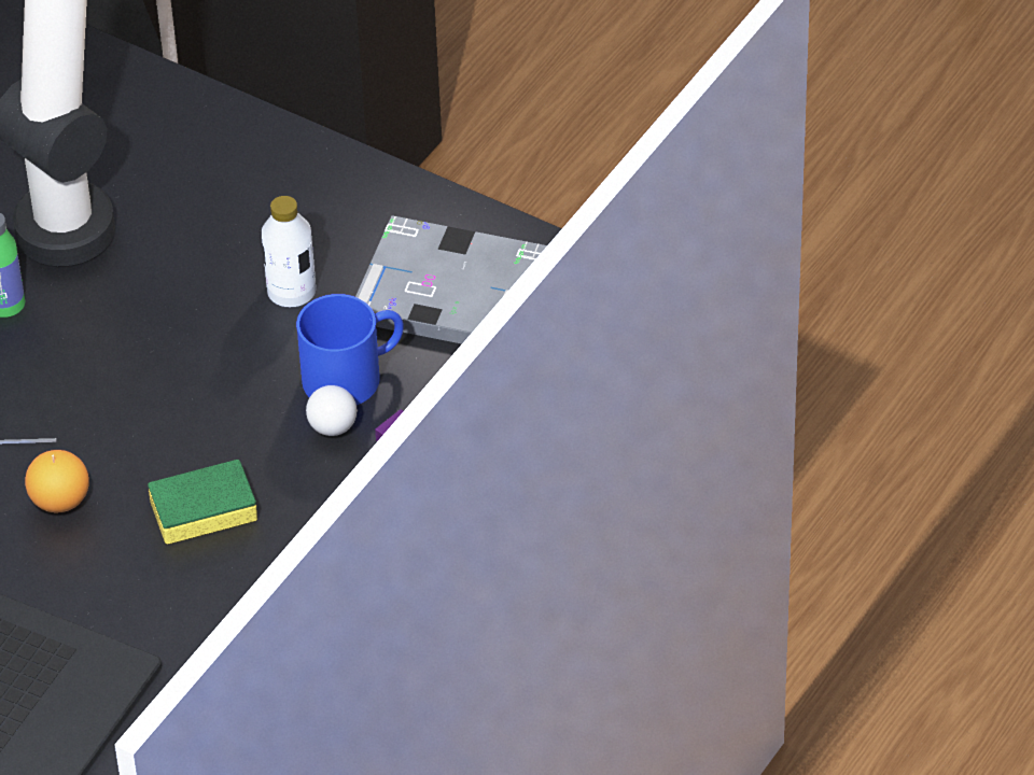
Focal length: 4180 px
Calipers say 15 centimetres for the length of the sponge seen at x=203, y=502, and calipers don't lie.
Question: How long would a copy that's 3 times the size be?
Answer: 45 centimetres

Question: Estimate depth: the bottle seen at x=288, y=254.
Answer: 664 centimetres

